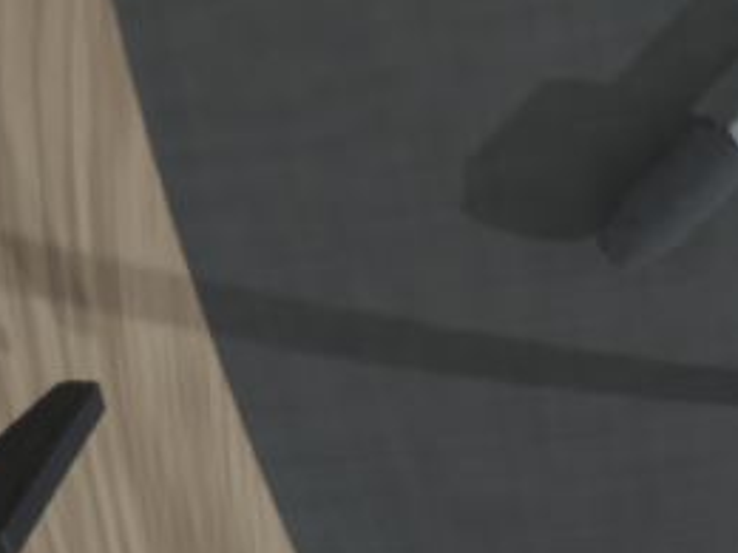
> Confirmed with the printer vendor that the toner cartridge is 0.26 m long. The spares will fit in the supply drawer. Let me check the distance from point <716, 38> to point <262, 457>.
0.091 m.
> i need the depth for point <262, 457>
0.128 m.
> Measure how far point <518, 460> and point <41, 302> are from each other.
0.077 m.
